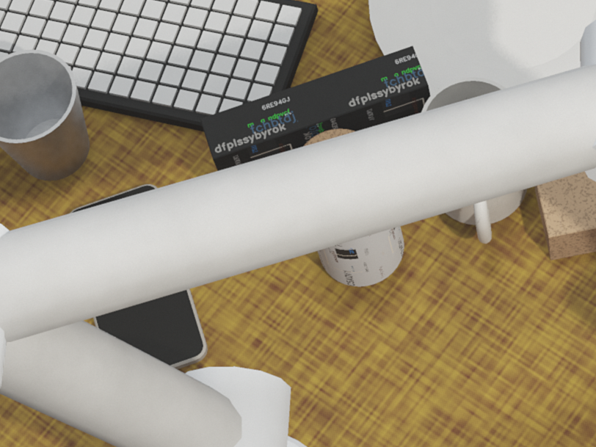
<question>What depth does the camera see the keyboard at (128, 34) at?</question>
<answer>153 centimeters</answer>
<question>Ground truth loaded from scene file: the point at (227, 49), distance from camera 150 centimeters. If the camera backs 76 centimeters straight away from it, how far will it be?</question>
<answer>226 centimeters</answer>
